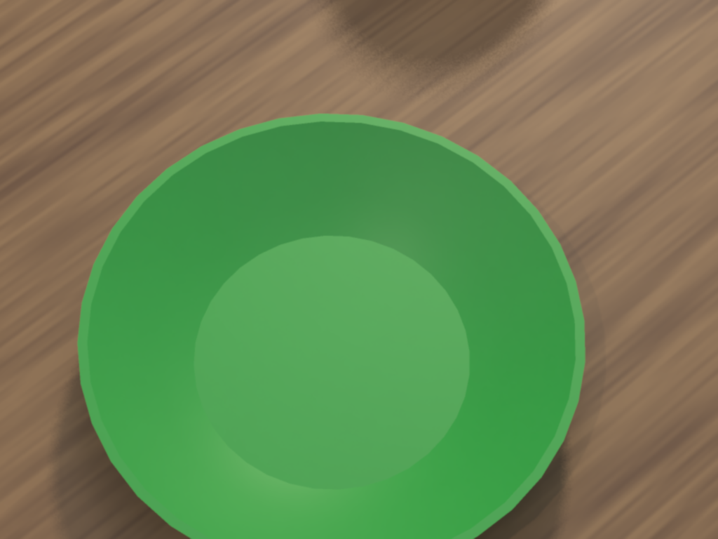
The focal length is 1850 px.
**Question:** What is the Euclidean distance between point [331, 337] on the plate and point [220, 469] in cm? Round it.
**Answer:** 6 centimetres

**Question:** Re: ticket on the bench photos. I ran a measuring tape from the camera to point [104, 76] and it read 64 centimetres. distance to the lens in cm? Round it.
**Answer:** 64 centimetres

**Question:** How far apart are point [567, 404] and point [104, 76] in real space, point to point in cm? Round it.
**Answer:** 20 centimetres

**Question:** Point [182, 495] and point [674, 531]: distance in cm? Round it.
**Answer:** 15 centimetres

